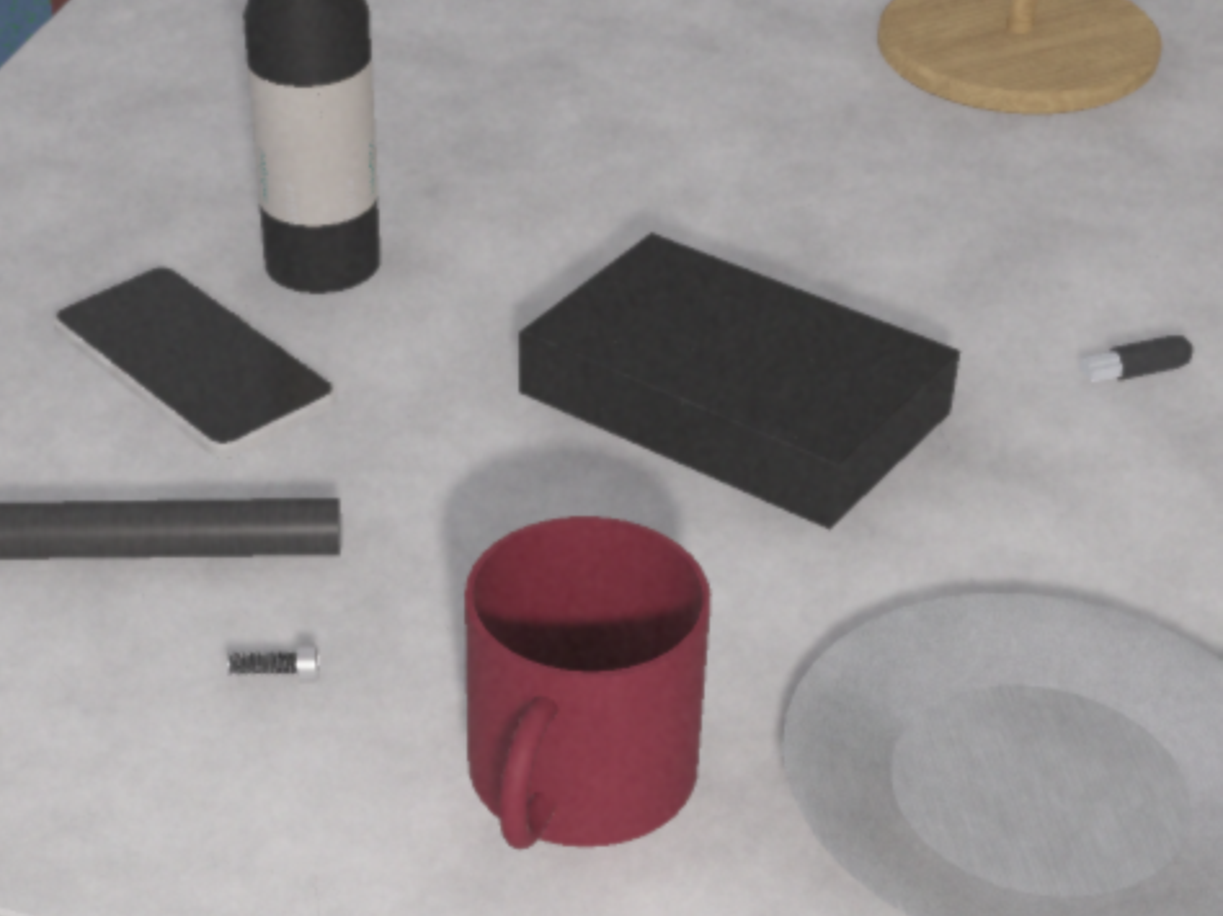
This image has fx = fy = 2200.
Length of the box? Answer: approximately 178 millimeters
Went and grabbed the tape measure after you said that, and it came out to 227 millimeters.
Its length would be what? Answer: 227 millimeters
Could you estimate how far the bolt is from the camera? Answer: approximately 1132 millimeters
